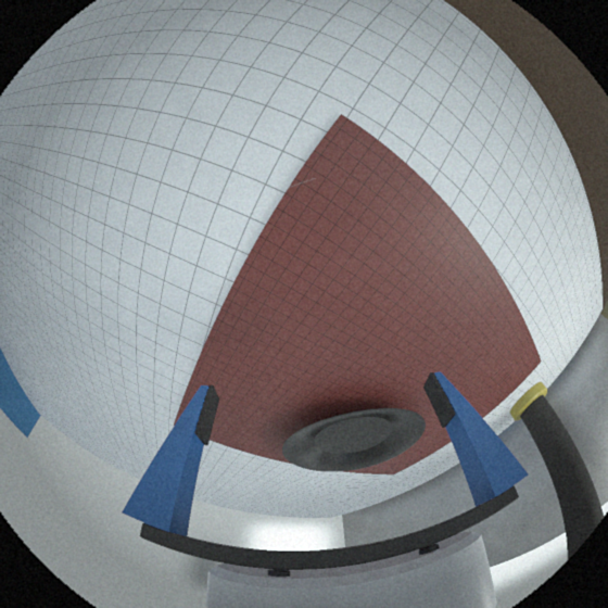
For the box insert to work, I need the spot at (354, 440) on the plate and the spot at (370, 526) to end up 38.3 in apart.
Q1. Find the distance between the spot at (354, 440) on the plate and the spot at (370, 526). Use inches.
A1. around 30 in

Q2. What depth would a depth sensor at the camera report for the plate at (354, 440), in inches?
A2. around 9.3 in

